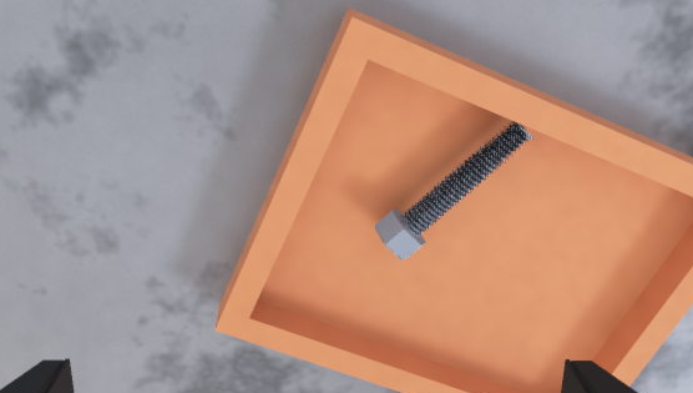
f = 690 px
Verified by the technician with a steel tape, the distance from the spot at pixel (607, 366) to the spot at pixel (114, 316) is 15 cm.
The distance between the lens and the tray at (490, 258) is 20.2 cm.
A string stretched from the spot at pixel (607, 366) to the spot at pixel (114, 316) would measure 15 cm.
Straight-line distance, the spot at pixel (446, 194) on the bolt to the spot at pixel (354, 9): 5.3 cm.
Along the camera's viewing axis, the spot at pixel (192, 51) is 17.4 cm out.
